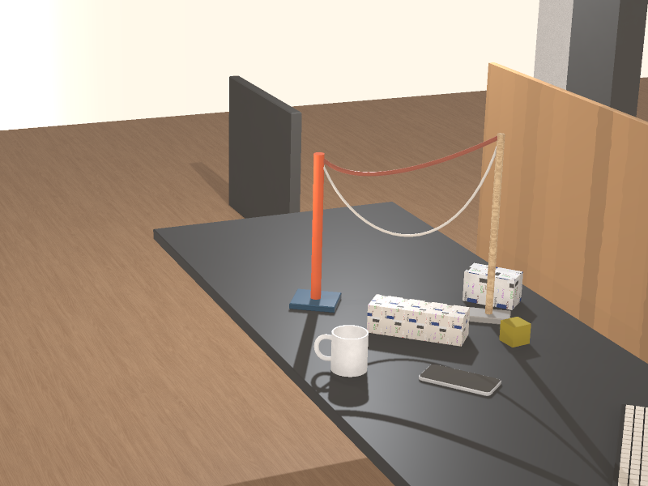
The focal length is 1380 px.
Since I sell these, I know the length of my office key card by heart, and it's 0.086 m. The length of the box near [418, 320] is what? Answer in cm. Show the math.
Depth: about 302.7 cm
Endpoints: (367, 312), (468, 327)
Apparent size = sqrt((468 - 367)^2 + (327 - 312)^2) = 102 px
True size = depth * apparent size / focal length = 302.7 * 102 / 1380 = 22.4 cm
